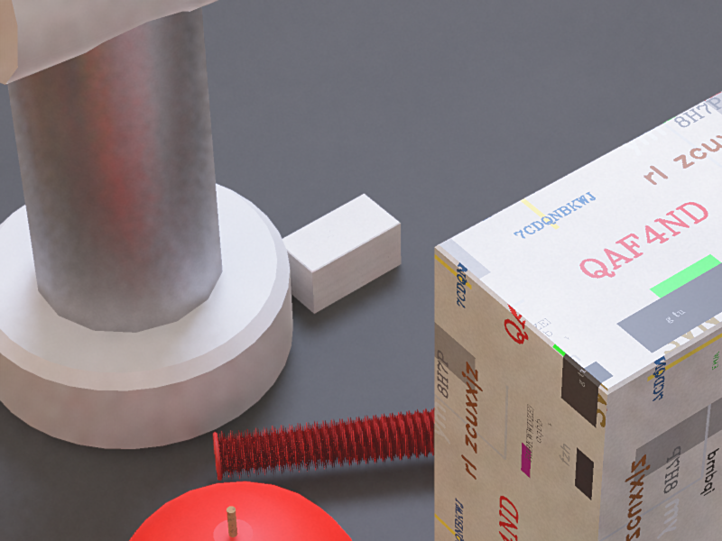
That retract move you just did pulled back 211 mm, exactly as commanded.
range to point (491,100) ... 954 mm.
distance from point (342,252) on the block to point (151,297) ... 83 mm.
